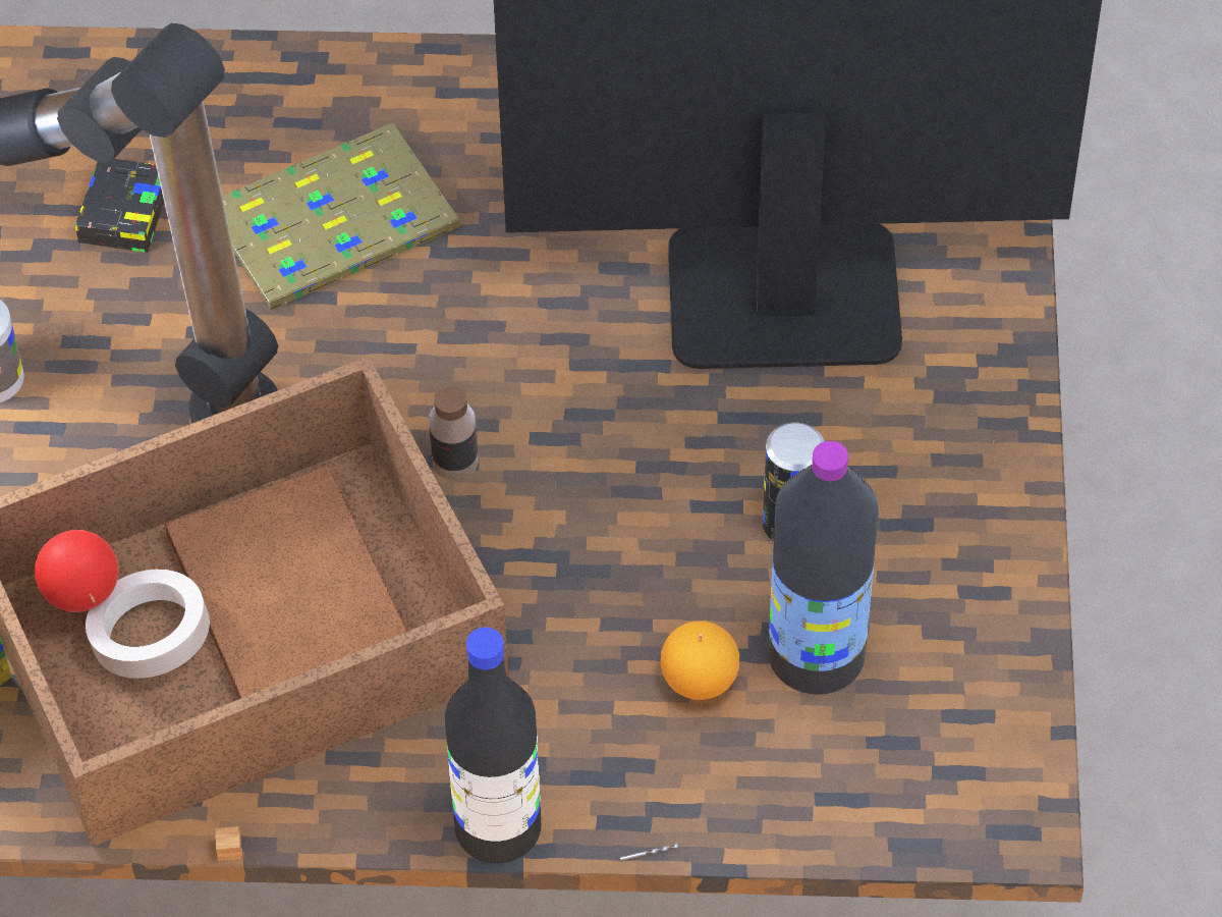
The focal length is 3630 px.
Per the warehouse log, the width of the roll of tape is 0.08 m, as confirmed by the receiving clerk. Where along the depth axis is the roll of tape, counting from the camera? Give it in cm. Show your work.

Actual span = 8.0 cm (given)
Edge pixels: (90, 645), (204, 602)
Span in pixels = √((204 - 90)² + (645 - 602)²) = 122 px
Distance from the camera = focal length × actual span / span in pixels = 3630 × 8.0 / 122 = 238.0 cm
